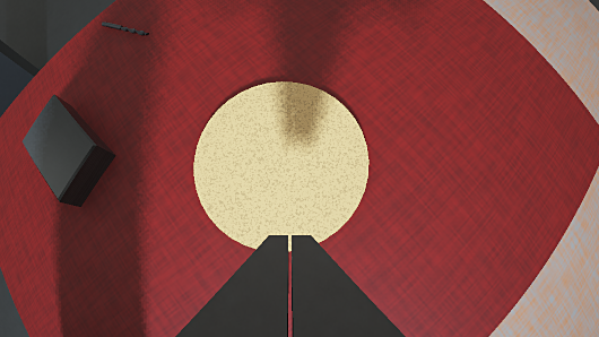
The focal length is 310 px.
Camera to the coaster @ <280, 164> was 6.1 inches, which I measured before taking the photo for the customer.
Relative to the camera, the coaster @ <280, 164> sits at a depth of 6.1 inches.
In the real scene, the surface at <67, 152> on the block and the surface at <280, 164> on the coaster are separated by 4.9 inches, point to point.
